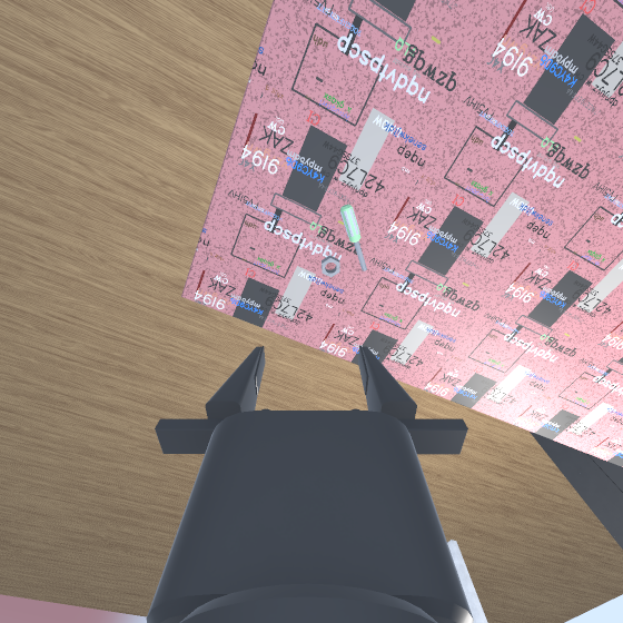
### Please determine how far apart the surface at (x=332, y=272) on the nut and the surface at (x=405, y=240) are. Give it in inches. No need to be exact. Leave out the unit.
4

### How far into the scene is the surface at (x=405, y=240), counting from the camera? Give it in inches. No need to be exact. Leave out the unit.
17

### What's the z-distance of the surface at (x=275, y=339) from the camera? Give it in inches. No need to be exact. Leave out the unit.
63

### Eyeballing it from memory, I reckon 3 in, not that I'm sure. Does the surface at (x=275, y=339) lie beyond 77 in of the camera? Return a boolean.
false

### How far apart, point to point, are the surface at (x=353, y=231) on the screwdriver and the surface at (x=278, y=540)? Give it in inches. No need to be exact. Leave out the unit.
15

